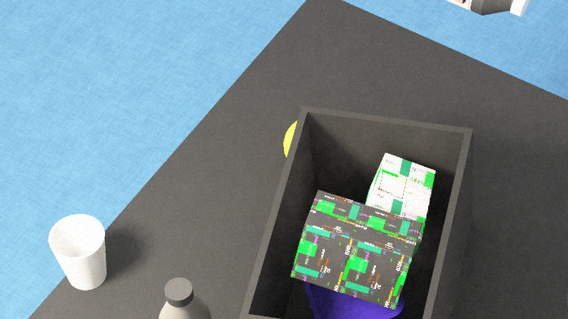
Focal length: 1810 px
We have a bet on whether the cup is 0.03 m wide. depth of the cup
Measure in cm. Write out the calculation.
Physical span ≈ 5.9 cm
Opposite edges: (53, 253), (105, 250)
Span in the image = √((105 − 53)² + (253 − 250)²) = 52 px
Distance = focal length × physical span ÷ span in the image = 1810 × 5.9 ÷ 52 = 205.4 cm
